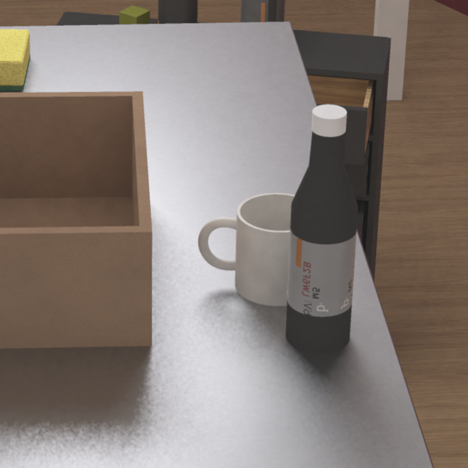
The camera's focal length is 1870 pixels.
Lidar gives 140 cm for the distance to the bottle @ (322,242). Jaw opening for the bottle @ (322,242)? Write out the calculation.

Depth ≈ 140.0 cm (your figure)
Edge pixels: (290, 227), (356, 230)
Apparent size = √((356 - 290)² + (230 - 227)²) = 66 px
Physical size = depth × apparent size / focal length = 140.0 × 66 / 1870 = 4.9 cm
